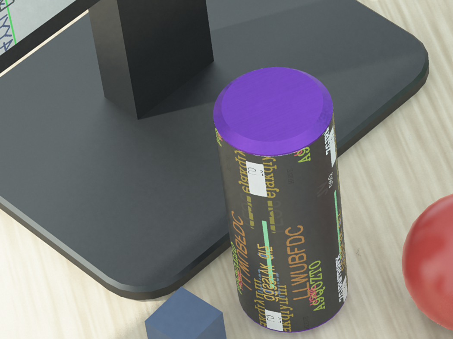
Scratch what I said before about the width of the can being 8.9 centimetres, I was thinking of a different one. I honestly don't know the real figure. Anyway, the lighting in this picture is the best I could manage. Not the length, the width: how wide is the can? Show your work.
Distance ≈ 107.9 cm
Edges: (225, 204), (340, 195)
Size in pixels = √((340 - 225)² + (204 - 195)²) = 115 px
Focal length ≈ 2380 px
Real size = distance · size in pixels / focal length = 107.9 · 115 / 2380 = 5.2 cm
